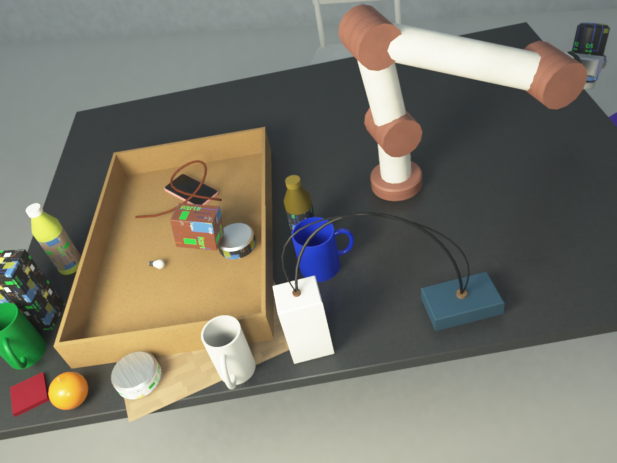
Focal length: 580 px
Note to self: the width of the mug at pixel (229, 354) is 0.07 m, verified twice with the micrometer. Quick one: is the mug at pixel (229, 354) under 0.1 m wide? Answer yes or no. Yes.
